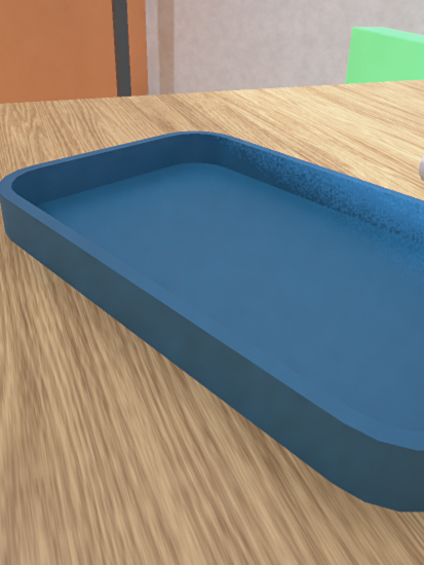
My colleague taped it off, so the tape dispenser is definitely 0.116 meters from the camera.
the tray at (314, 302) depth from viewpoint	0.229 meters
